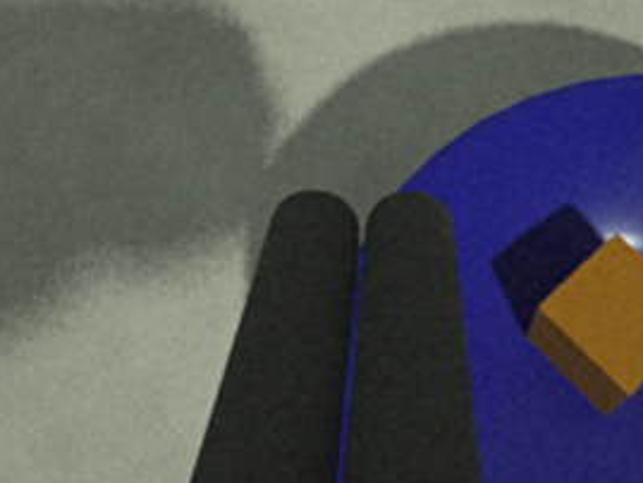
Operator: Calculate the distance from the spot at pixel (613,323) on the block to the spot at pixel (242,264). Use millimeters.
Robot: ~98 mm
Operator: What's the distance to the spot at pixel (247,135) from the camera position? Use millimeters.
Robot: ~226 mm
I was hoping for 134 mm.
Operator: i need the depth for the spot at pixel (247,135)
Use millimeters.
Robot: ~226 mm
